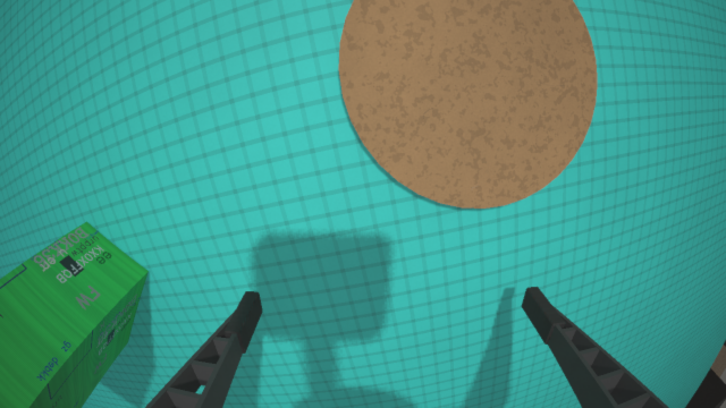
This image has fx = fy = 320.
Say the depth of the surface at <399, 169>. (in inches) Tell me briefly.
Maybe 4.4 in.
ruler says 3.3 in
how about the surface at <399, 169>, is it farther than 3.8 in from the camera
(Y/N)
N
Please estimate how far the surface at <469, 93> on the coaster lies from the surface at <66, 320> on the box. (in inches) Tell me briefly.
4.9 in
